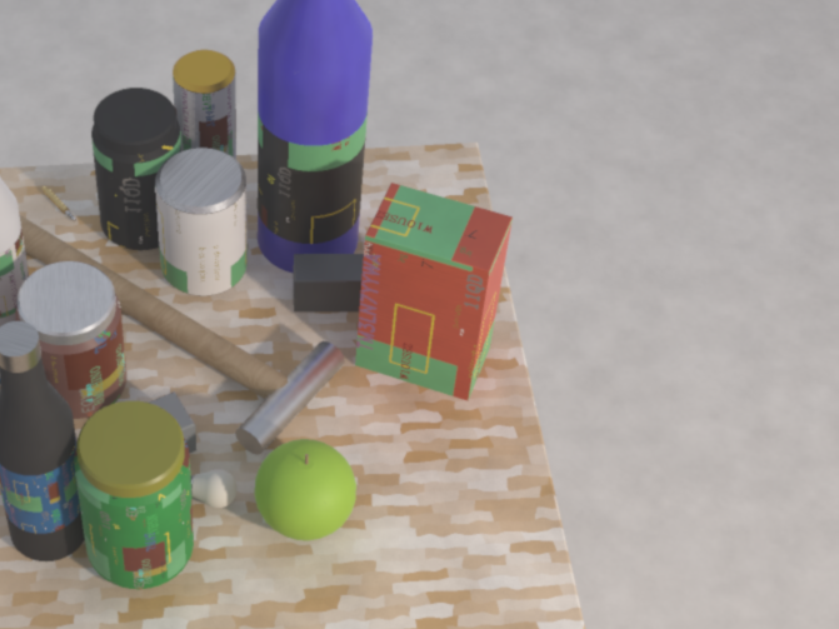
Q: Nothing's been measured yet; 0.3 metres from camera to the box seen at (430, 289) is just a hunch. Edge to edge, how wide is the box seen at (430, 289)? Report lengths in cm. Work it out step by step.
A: Depth ≈ 128.1 cm
Endpoints: (363, 272), (495, 310)
Apparent span = sqrt((495 - 363)^2 + (310 - 272)^2) = 137 px
Focal length ≈ 1680 px
Real span = depth * apparent span / focal length = 128.1 * 137 / 1680 = 10.4 cm
